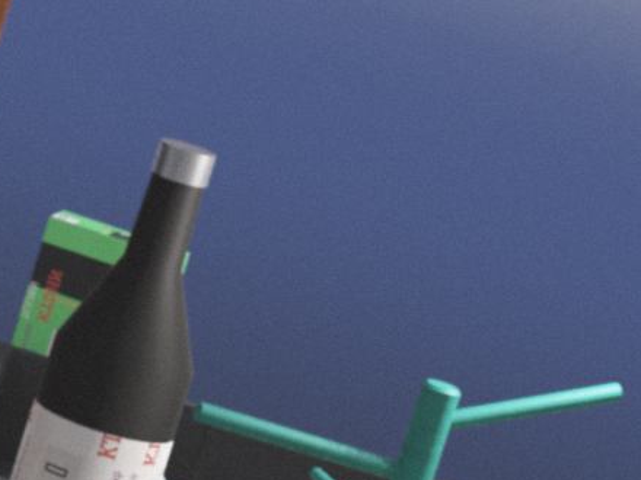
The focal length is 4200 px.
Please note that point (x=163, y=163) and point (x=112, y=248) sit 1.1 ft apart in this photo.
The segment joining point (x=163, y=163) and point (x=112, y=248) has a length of 1.1 ft.
